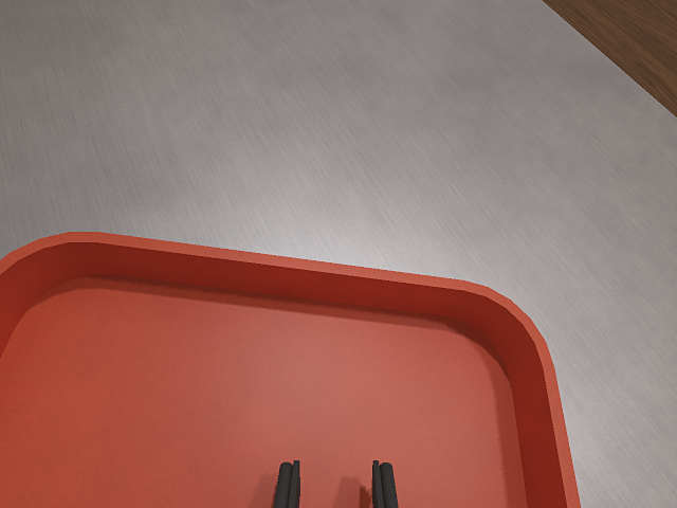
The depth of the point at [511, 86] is 22 cm.
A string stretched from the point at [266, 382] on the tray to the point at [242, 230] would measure 6 cm.
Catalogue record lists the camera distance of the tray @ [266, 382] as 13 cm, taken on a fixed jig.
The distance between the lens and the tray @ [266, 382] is 13 cm.
